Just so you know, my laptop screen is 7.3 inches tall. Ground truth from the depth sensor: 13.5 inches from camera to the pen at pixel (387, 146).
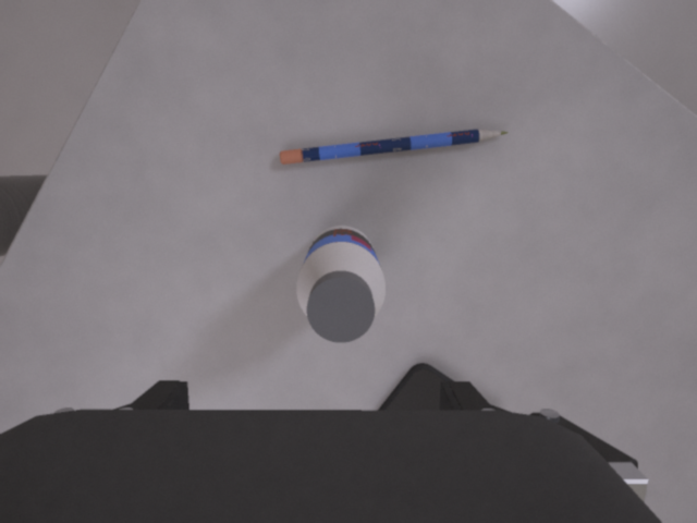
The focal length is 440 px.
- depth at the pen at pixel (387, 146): 13.5 inches.
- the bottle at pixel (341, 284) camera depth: 9.2 inches.
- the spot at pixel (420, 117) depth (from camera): 13.7 inches.
